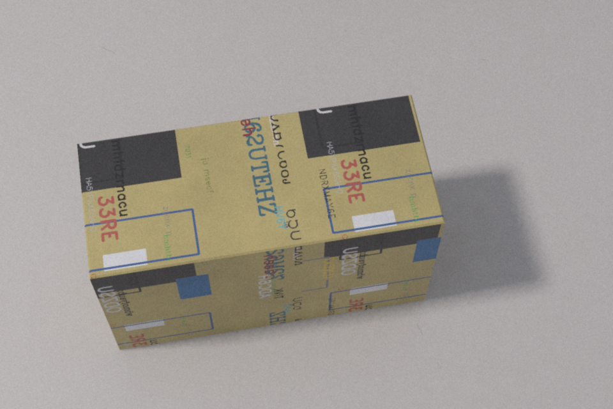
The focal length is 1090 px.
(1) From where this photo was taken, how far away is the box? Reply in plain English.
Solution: Along the camera's viewing axis, the box is 47.7 cm out.
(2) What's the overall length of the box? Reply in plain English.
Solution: The overall length of the box works out to 15.6 cm.
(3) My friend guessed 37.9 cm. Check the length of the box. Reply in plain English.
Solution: The true length of the box, not its pixel size, is 15.6 cm.
